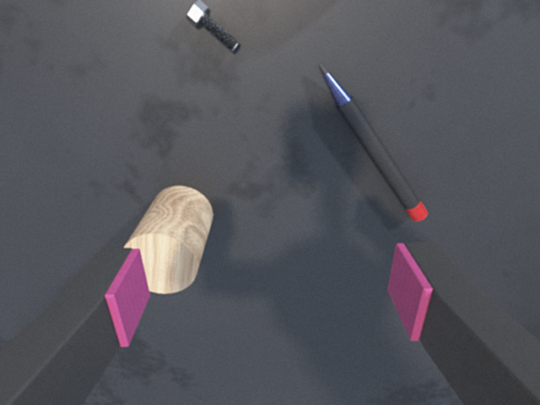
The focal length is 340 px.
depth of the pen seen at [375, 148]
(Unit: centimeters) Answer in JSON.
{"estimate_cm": 18.8}
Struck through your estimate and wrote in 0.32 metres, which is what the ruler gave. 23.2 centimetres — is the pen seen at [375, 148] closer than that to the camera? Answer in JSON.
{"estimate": false}
